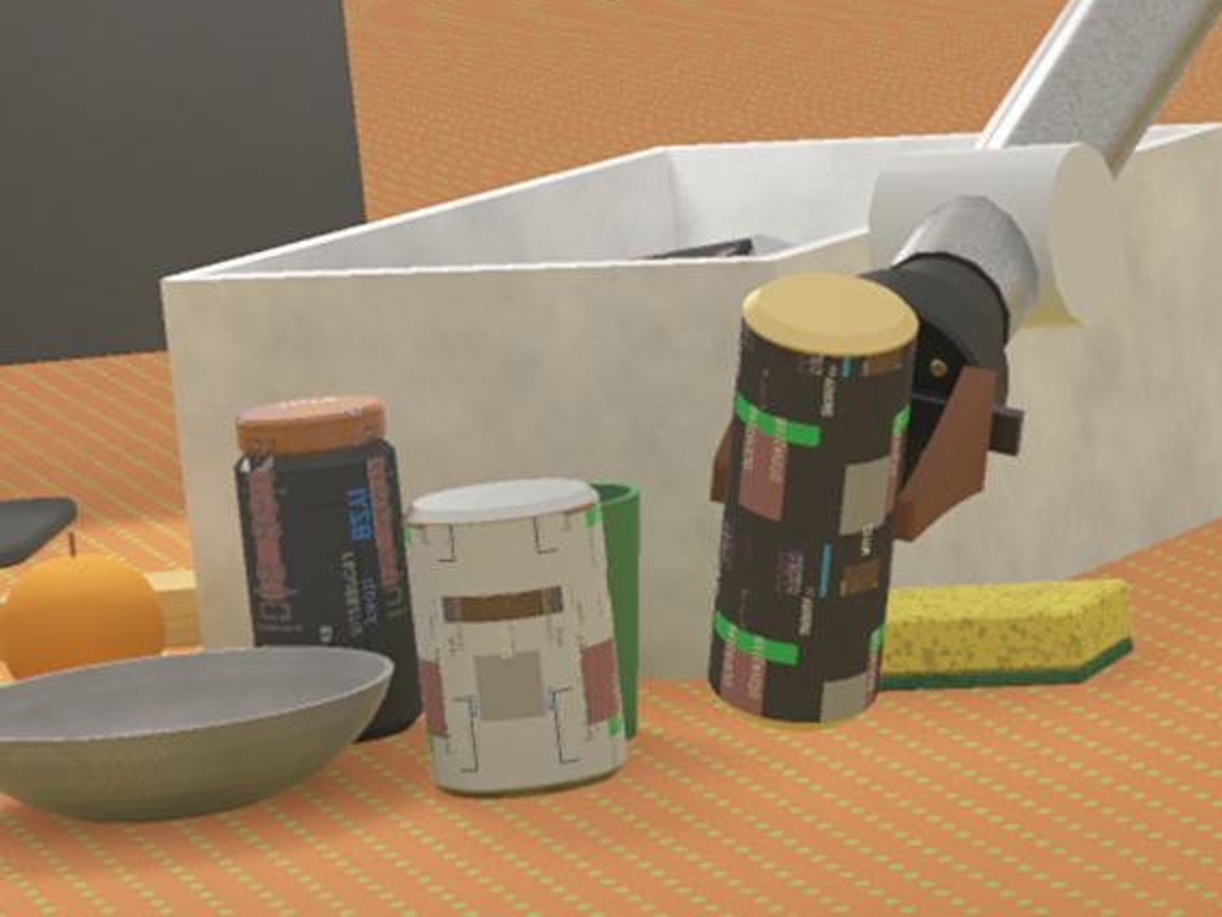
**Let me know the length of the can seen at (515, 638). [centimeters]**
12 cm

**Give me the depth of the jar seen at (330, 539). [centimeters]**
284 cm

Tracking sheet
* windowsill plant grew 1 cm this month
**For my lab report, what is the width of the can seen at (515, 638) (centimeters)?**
7 cm

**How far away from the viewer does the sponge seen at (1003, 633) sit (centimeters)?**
283 cm

